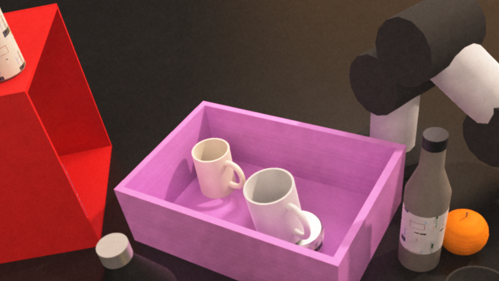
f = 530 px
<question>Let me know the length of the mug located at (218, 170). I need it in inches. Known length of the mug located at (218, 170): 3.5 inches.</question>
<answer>3.5</answer>
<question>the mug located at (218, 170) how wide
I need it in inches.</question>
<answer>2.2</answer>
